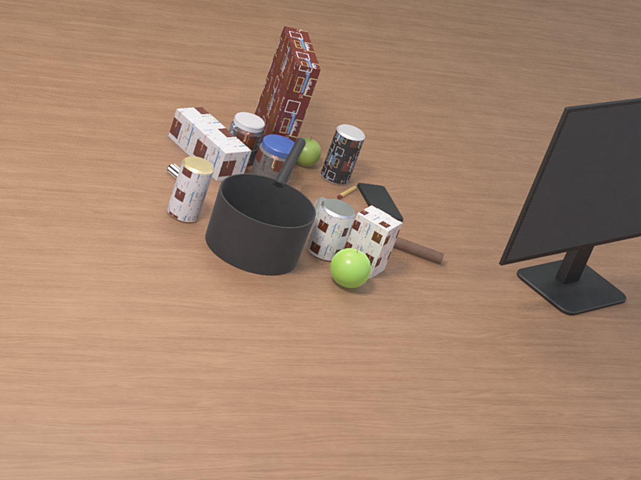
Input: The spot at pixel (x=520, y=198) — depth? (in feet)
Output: 14 feet
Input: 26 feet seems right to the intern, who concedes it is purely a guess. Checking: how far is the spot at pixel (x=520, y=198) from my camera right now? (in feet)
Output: 14 feet
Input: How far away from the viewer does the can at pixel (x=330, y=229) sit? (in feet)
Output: 12.1 feet
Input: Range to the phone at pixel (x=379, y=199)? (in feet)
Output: 13.2 feet
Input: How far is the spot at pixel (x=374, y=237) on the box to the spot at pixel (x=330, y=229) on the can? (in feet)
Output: 0.3 feet
